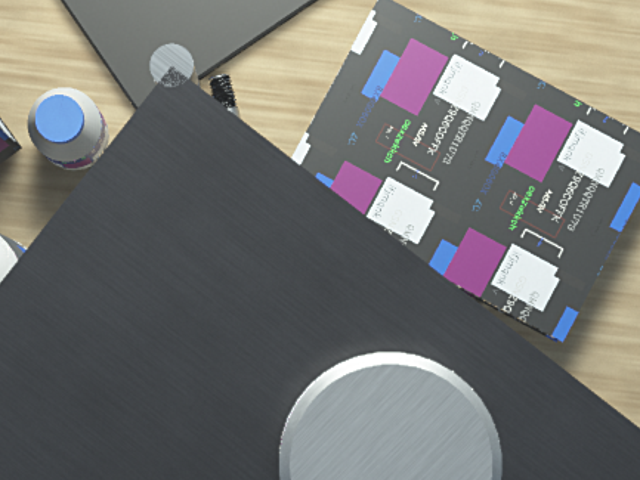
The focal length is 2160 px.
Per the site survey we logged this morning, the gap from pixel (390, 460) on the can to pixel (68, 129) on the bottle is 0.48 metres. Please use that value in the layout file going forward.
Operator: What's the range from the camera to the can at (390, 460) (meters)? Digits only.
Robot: 0.675
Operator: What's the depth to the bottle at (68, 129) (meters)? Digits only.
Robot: 1.113
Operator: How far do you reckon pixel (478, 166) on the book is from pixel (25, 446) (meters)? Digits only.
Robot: 0.516
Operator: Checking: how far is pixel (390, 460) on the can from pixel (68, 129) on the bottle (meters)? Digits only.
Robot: 0.48
